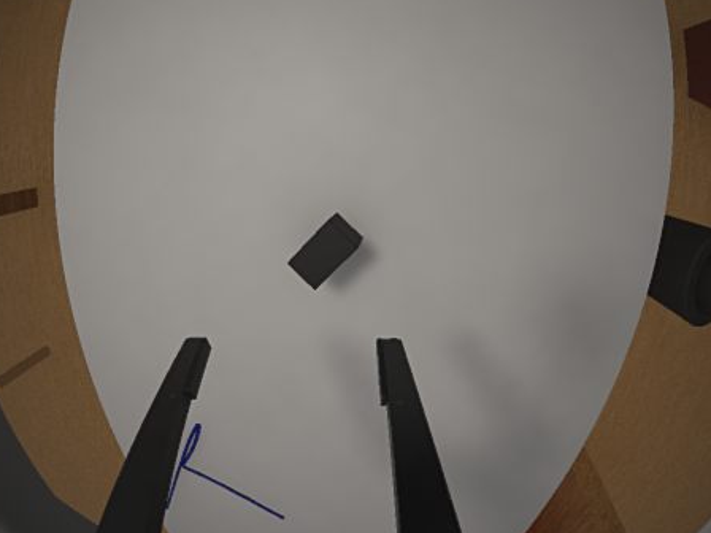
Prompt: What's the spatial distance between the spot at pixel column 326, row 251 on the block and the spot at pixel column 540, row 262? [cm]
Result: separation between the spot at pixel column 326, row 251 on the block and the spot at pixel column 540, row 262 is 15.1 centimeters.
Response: 15.1 centimeters

